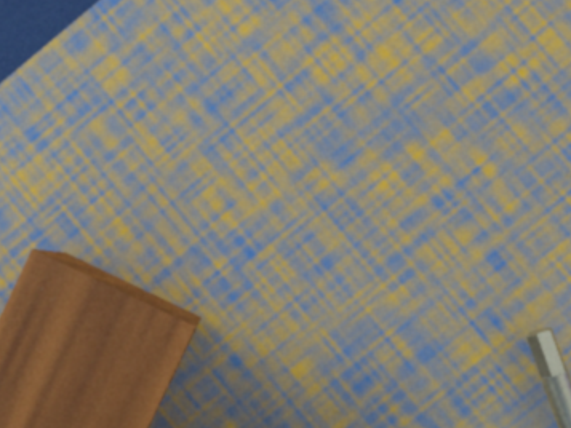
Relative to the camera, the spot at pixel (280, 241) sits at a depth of 18.5 centimeters.
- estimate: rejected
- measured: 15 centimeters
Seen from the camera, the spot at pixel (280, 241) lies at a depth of 15 centimeters.
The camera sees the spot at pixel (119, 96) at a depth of 15 centimeters.
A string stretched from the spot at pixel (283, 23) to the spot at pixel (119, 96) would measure 3.6 centimeters.
